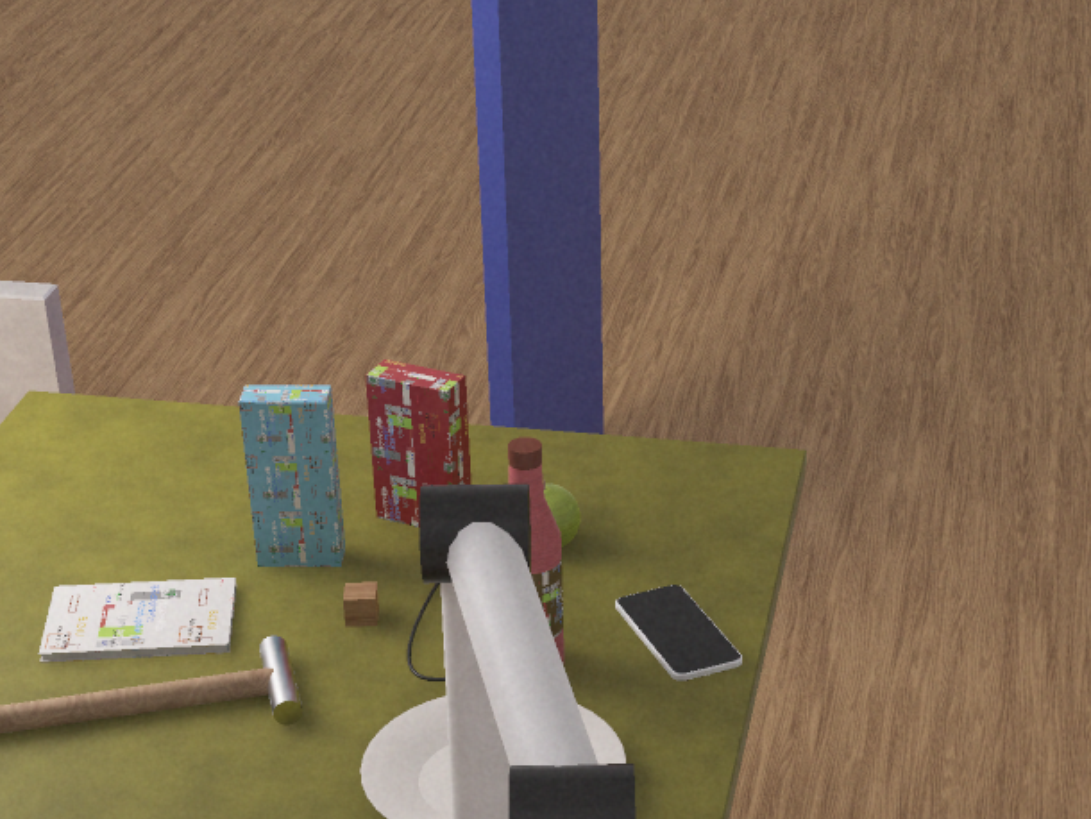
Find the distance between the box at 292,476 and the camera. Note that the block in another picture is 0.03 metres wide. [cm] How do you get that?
Actual size ≈ 8.7 cm
Edges: (250, 480), (337, 472)
Size in pixels = √((337 − 250)² + (480 − 472)²) = 87 px
Focal length ≈ 2270 px
Distance = focal length × actual size ÷ size in pixels = 2270 × 8.7 ÷ 87 = 227.0 cm
